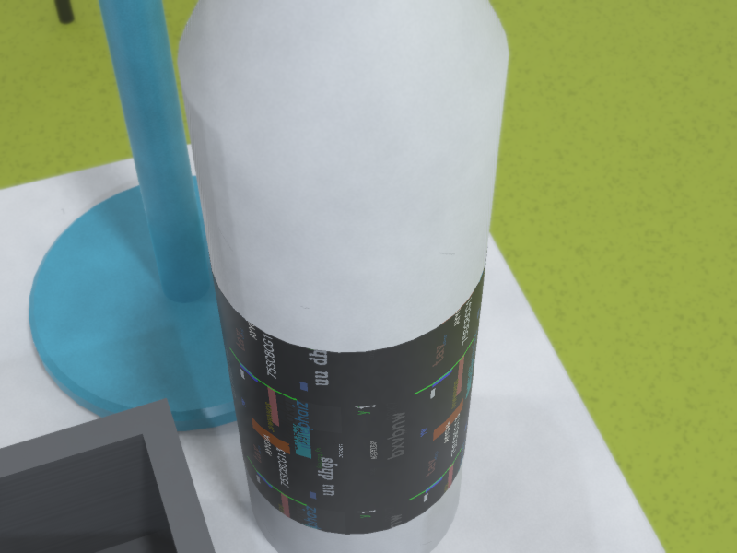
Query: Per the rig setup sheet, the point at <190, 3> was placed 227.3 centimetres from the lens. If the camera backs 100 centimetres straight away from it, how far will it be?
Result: Going by the figure you gave, it's 327.3 centimetres.
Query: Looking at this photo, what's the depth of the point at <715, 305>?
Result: Relative to the camera, the point at <715, 305> sits at a depth of 180.8 centimetres.
